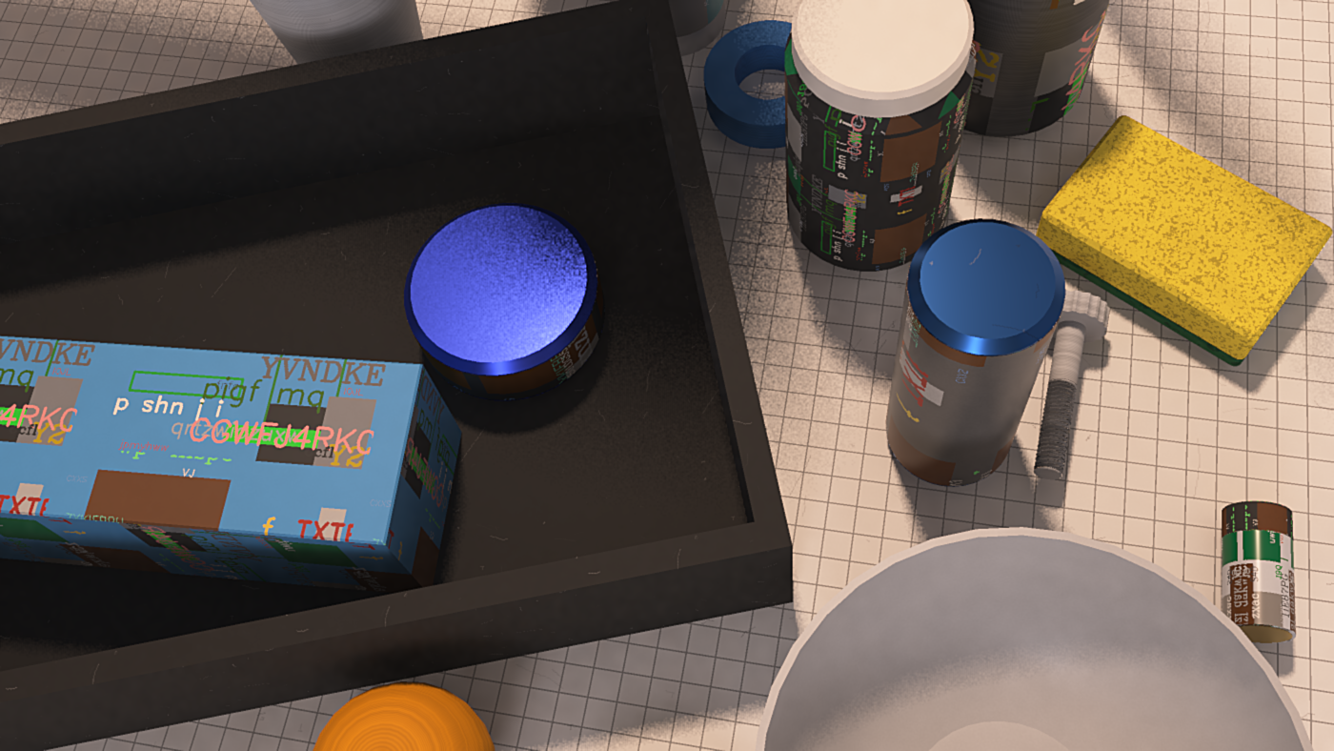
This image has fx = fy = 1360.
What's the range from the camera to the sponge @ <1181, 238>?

579 millimeters

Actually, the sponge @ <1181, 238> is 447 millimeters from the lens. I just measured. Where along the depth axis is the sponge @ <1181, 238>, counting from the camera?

447 millimeters

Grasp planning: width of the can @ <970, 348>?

40 millimeters

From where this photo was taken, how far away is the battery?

401 millimeters

